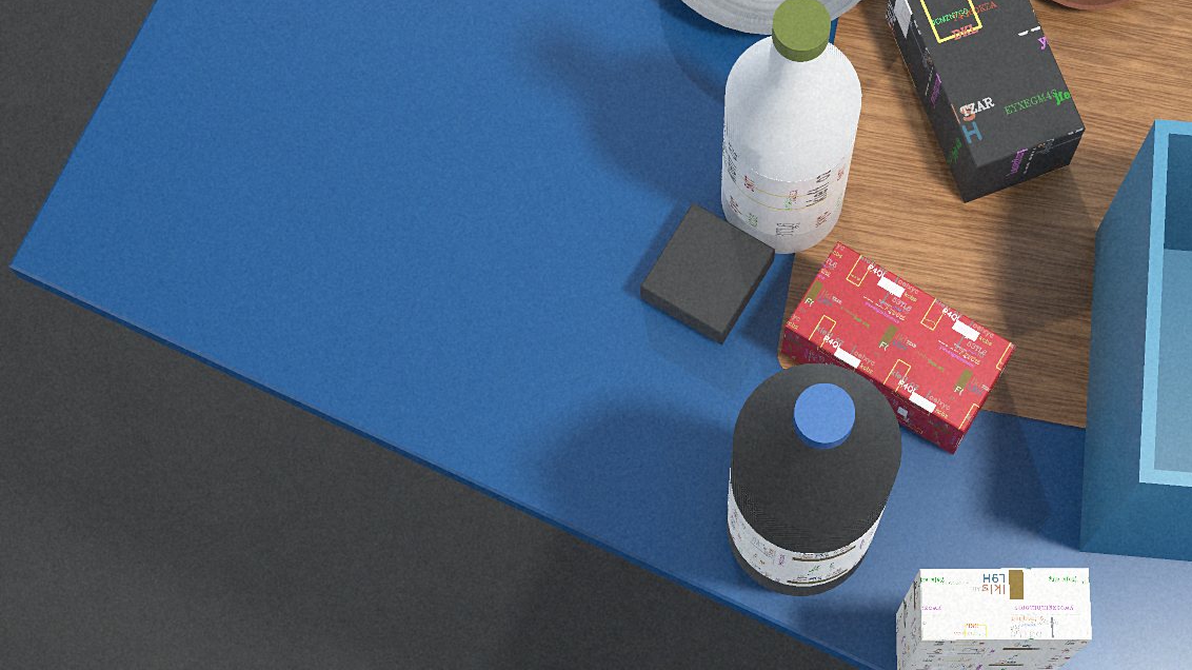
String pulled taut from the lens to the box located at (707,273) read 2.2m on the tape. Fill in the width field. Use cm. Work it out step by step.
Distance: about 220.0 cm, as given
Edge pixels: (664, 246), (748, 298)
Size in pixels = sqrt((748 - 664)^2 + (298 - 246)^2) = 99 px
Focal length: about 2670 px
Actual size = distance * size in pixels / focal length = 220.0 * 99 / 2670 = 8.2 cm
